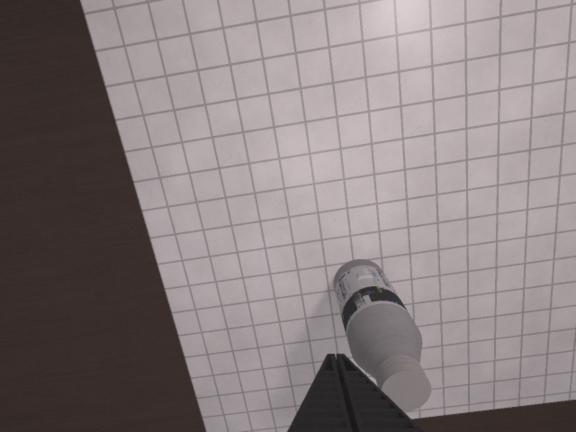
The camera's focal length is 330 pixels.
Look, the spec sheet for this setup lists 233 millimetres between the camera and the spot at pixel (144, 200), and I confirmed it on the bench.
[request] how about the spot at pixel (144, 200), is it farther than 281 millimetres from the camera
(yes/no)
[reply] no
